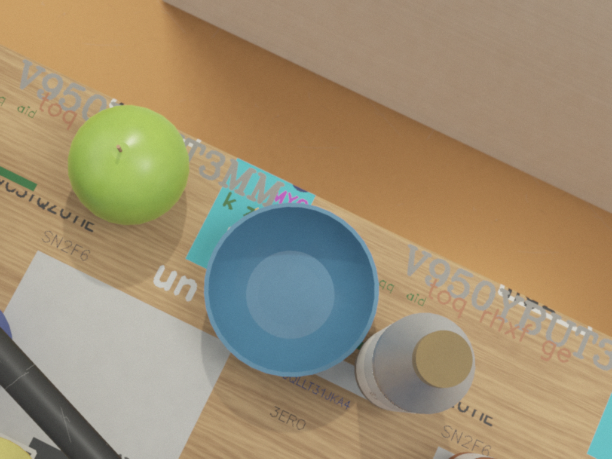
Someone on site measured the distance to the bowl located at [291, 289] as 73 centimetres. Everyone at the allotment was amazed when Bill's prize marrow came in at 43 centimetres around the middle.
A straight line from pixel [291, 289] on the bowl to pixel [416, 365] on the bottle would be 22 centimetres long.
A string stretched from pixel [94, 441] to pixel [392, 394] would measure 19 centimetres.
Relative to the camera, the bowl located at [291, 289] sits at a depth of 73 centimetres.
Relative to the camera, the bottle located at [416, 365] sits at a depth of 52 centimetres.
